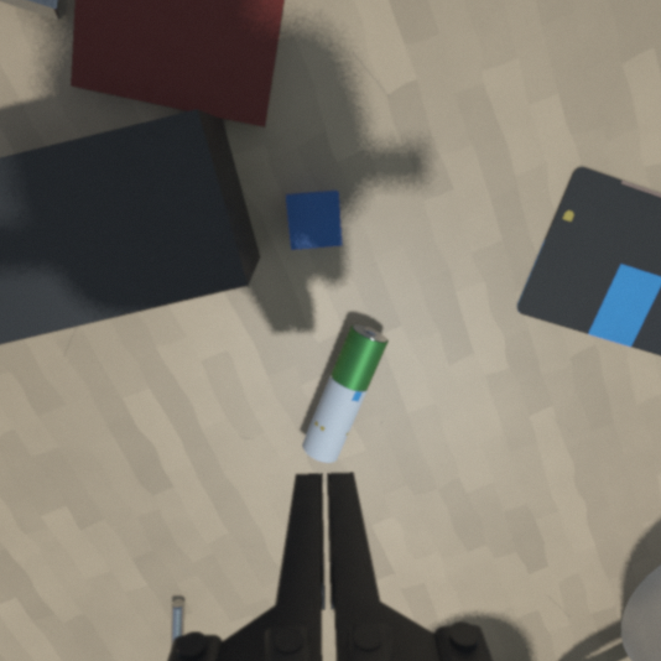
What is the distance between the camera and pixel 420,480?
21.9 cm
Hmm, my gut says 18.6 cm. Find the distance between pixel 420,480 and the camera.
21.9 cm
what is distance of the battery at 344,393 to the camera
19 cm
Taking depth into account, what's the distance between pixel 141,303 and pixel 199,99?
6.8 cm
